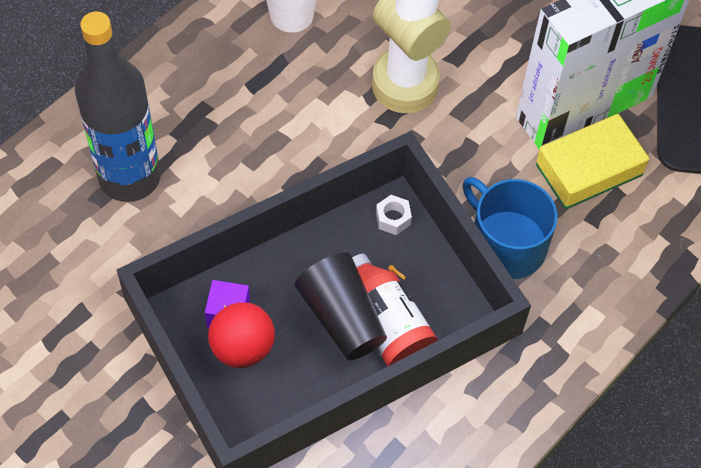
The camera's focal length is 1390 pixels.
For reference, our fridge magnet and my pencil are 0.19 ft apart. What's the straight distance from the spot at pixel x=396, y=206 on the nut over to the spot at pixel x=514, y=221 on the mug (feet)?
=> A string stretched from the spot at pixel x=396, y=206 on the nut to the spot at pixel x=514, y=221 on the mug would measure 0.5 ft.
